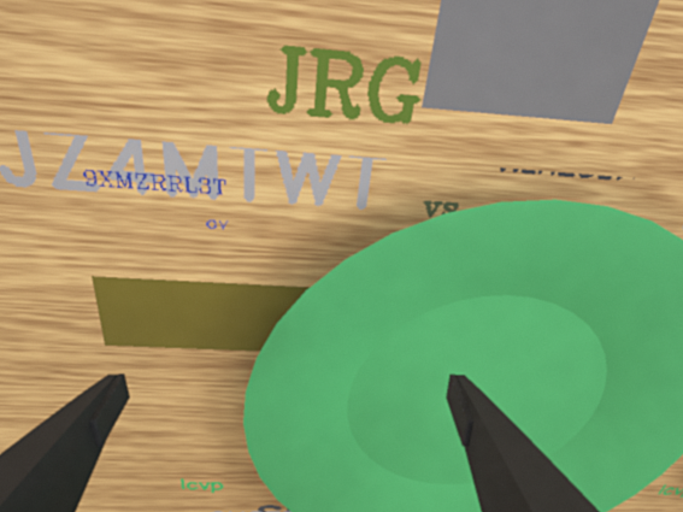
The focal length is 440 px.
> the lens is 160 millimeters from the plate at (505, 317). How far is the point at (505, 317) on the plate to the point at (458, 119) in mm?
Approximately 73 millimeters.
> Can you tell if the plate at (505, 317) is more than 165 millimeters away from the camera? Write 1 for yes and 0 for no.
0
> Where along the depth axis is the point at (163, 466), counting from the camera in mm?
Approximately 192 millimeters.
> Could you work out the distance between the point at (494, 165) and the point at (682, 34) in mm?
Approximately 58 millimeters.
